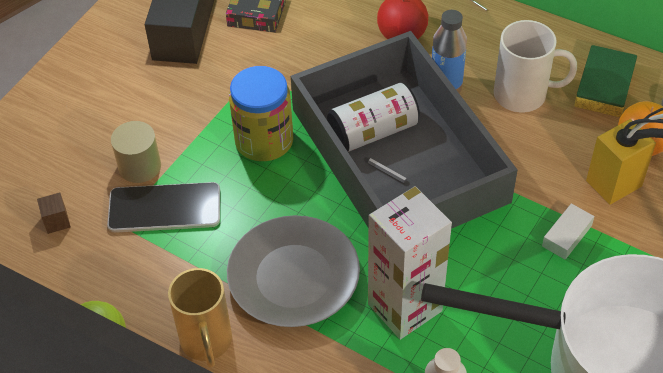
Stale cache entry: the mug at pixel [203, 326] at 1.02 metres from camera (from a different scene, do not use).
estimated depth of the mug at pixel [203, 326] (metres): 1.38
